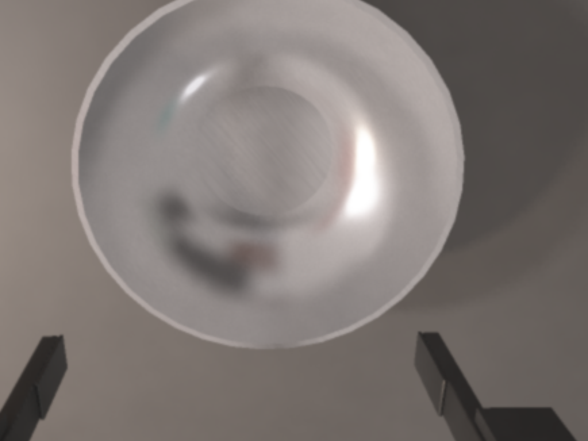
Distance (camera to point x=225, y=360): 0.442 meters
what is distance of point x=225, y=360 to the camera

0.442 meters.

